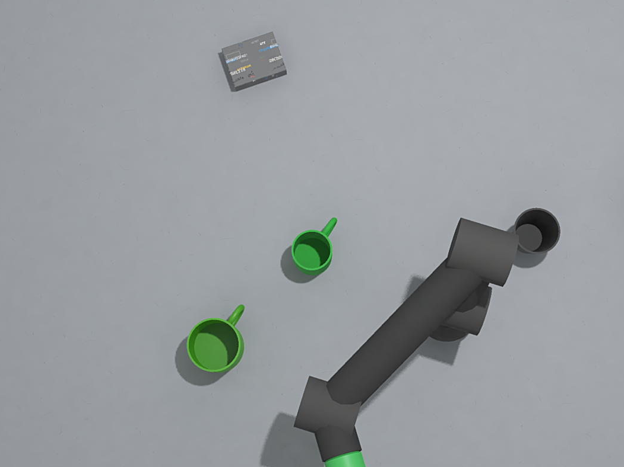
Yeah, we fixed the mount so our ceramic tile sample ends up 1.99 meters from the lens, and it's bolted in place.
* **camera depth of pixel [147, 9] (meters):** 1.93
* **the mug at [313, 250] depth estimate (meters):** 1.86
